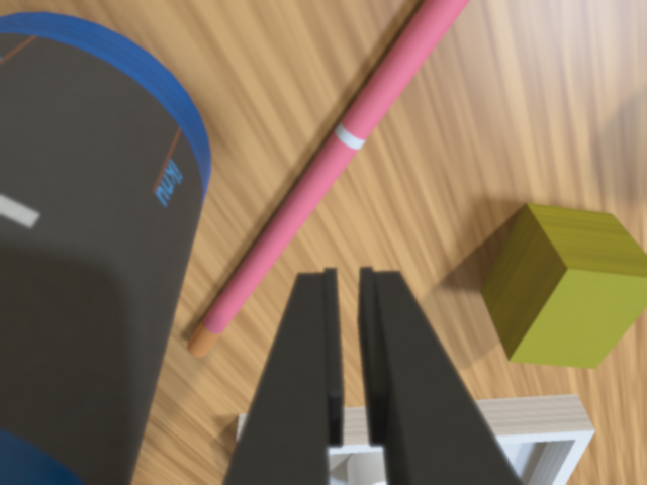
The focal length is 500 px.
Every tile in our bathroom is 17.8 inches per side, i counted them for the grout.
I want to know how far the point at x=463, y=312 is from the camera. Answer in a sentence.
Measured from the camera, the point at x=463, y=312 is 6.6 inches away.
